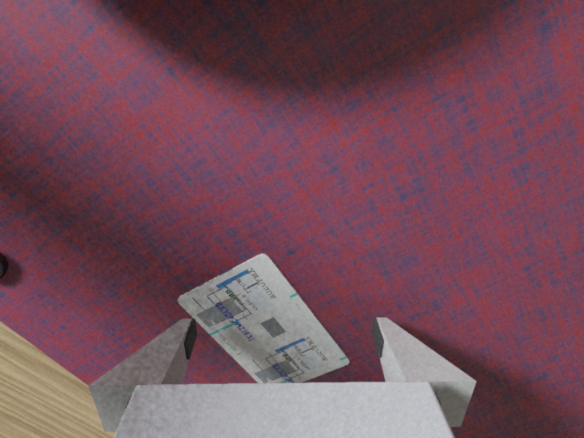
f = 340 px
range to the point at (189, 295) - 170 mm.
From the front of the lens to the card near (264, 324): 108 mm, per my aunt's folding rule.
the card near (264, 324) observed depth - 108 mm.
